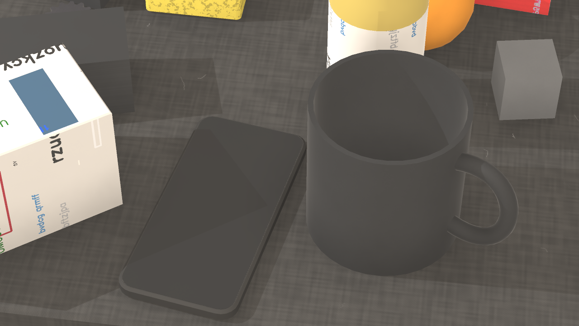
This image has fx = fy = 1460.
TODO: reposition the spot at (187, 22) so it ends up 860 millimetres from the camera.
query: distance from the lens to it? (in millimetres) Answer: 952 millimetres
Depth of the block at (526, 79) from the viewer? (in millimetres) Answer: 866 millimetres
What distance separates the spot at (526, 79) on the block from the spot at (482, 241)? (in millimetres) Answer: 126 millimetres
